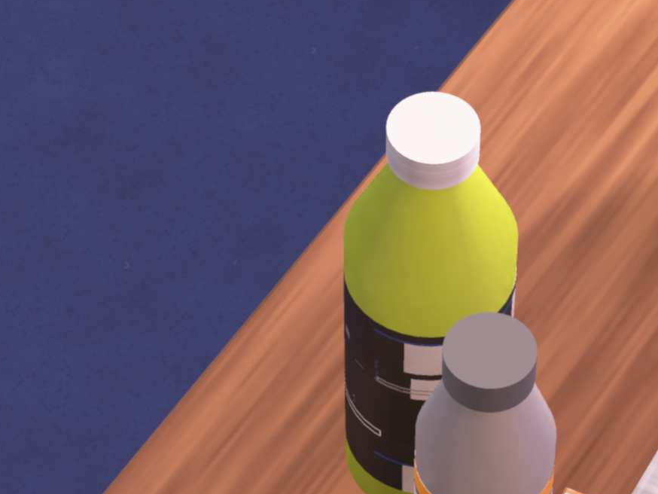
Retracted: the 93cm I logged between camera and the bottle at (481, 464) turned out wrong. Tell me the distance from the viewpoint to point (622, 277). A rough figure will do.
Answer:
Roughly 122cm from the viewpoint.
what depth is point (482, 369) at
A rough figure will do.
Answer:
It's roughly 101cm from the lens.
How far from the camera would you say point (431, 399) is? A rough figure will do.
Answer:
It's about 104cm away.
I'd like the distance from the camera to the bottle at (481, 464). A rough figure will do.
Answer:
Roughly 103cm from the viewpoint.
